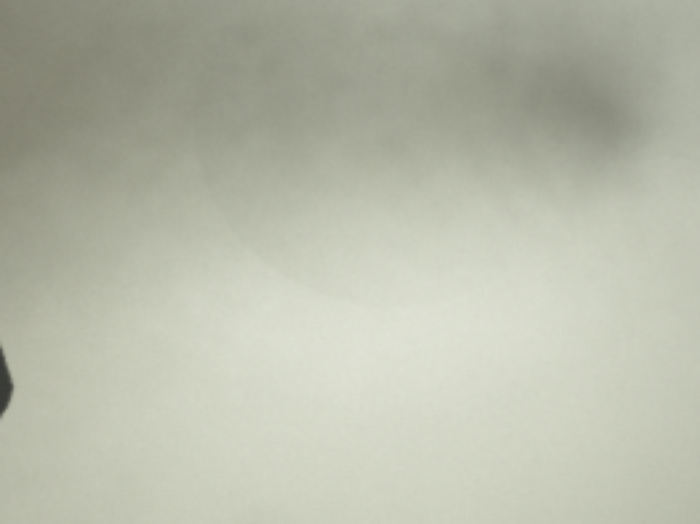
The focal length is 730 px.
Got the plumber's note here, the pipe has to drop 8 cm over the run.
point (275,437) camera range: 16.2 cm
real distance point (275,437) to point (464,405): 4.1 cm
